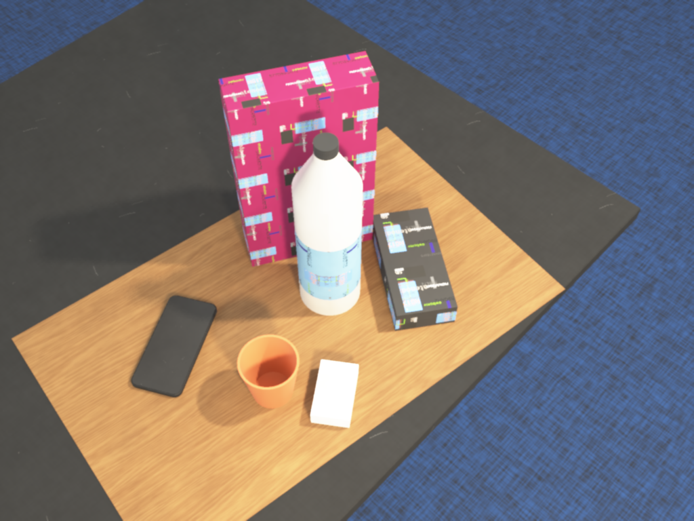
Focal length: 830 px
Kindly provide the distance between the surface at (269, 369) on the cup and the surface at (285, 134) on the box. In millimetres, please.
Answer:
320
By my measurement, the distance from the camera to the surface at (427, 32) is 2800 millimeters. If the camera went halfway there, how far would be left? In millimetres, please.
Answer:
1400
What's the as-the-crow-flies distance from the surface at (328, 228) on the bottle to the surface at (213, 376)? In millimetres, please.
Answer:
290
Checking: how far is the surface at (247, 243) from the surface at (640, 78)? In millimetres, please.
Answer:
1849
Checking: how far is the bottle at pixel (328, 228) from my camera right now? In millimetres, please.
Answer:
1084
